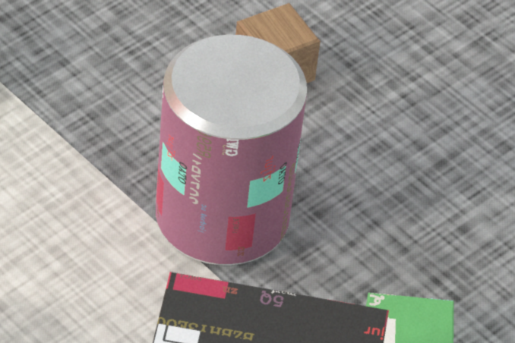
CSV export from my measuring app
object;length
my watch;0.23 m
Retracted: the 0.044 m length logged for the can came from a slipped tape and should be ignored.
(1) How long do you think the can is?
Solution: 0.125 m
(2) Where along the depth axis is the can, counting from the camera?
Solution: 1.115 m
